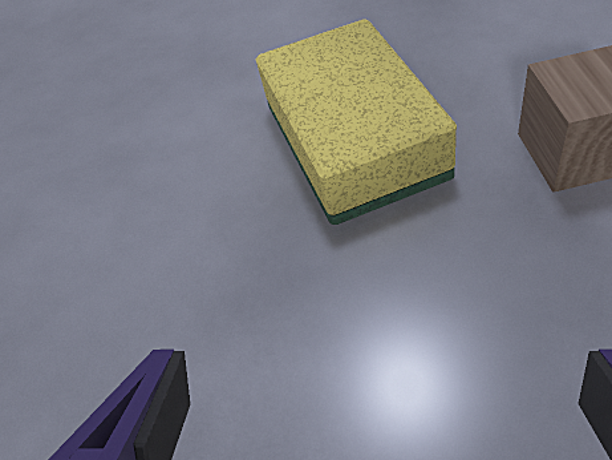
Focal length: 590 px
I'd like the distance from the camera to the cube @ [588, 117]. 8.8 inches
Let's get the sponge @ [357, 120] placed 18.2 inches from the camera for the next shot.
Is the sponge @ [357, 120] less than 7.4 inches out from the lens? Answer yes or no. no
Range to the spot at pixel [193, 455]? 8.2 inches
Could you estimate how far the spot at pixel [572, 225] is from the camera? 9.5 inches
